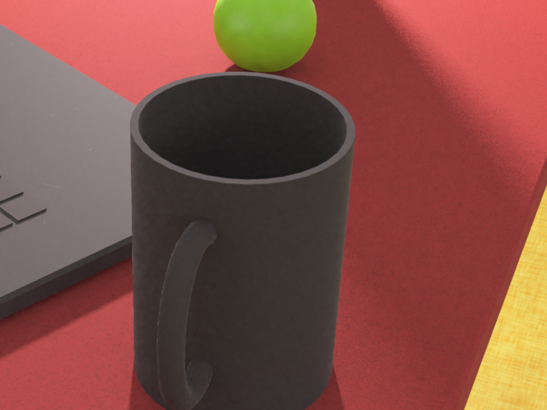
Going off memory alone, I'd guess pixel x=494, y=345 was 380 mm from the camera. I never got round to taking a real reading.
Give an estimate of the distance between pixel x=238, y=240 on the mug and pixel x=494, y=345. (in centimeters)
111.2 cm

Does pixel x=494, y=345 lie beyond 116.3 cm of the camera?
yes

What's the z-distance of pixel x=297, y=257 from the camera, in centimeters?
45 cm

